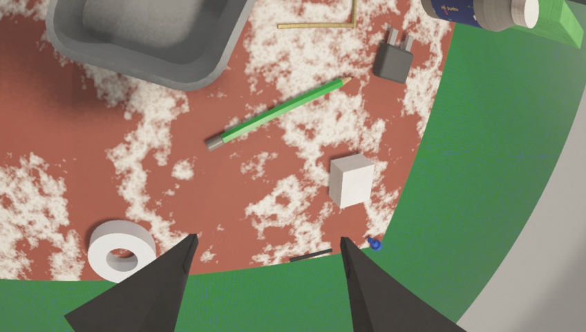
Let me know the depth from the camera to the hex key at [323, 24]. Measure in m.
0.231 metres
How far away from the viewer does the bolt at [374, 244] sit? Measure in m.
0.397 metres
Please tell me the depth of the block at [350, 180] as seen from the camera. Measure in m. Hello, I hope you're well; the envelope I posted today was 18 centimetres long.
0.297 metres
